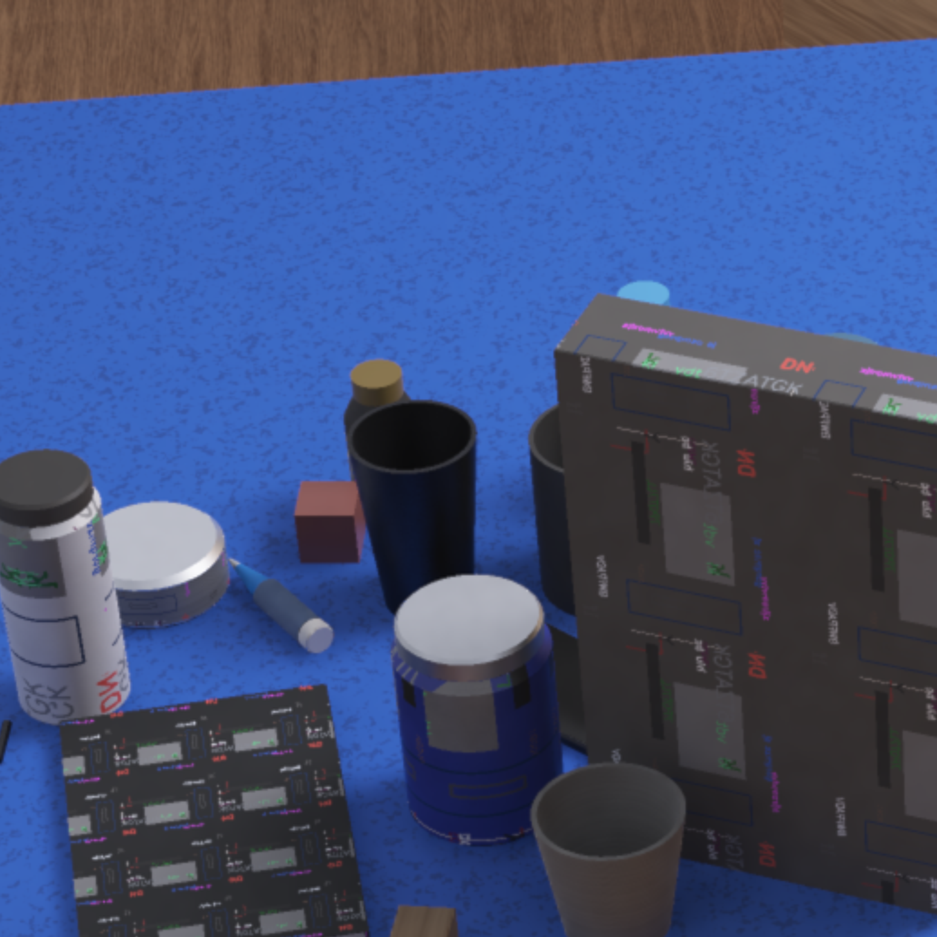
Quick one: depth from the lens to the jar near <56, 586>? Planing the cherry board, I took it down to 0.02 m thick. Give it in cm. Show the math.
Real span: about 15.4 cm
Edges: (32, 450), (81, 717)
Span in the image = sqrt((81 - 32)^2 + (717 - 450)^2) = 271 px
Focal length: about 4430 px
Depth = focal length * real span / span in the image = 4430 * 15.4 / 271 = 251.7 cm
